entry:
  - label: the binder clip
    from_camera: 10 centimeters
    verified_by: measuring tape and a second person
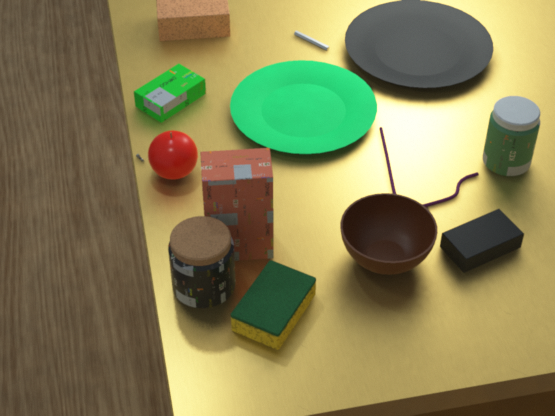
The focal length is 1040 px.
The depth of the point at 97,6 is 335 centimeters.
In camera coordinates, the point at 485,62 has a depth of 182 centimeters.
